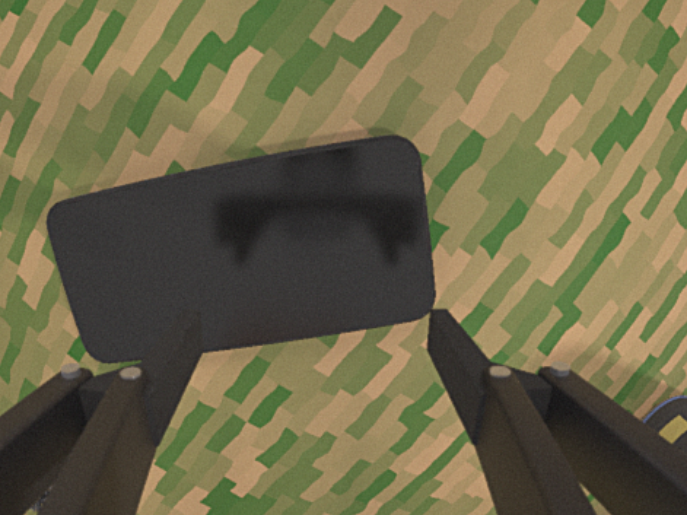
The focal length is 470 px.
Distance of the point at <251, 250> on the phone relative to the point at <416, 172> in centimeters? 6.8 cm
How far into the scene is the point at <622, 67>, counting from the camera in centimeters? 17.1 cm
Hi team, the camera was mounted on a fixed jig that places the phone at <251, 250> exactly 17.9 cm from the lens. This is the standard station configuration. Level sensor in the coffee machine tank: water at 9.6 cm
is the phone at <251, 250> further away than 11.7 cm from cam Yep
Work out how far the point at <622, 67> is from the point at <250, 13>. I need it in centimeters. 16 cm
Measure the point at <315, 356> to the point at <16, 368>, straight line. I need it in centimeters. 15.7 cm
